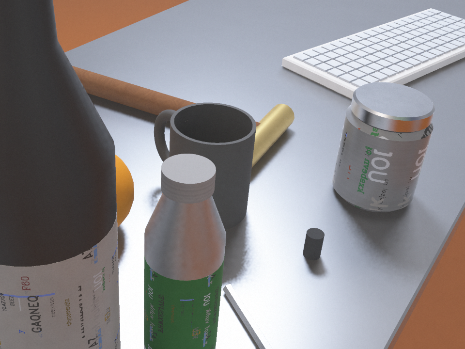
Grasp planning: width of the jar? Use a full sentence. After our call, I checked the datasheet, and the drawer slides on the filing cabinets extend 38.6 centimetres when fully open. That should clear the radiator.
In reality, the jar is 7.4 centimetres wide.
